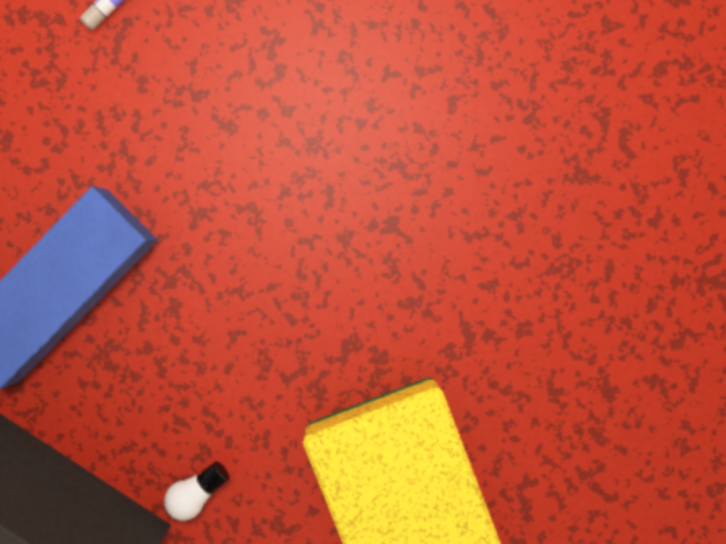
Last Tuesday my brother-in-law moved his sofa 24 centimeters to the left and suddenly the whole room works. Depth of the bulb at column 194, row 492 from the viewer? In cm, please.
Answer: 35 centimeters
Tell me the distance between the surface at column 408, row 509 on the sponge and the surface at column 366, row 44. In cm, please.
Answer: 22 centimeters
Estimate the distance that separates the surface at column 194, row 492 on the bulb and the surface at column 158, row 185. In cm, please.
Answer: 15 centimeters
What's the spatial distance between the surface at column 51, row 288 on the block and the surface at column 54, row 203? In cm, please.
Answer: 5 centimeters
